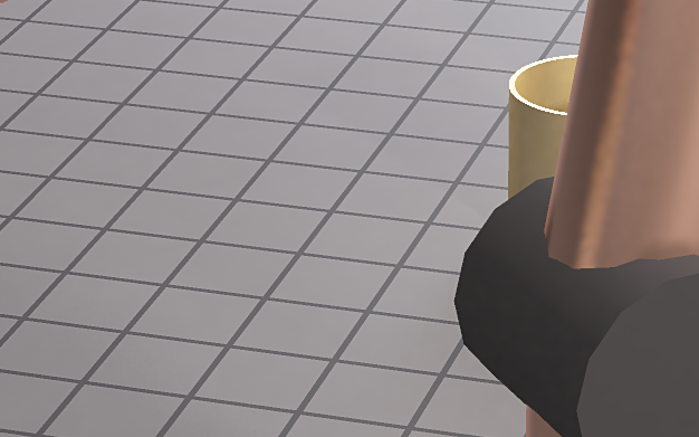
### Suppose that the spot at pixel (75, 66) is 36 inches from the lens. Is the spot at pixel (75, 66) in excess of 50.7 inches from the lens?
No

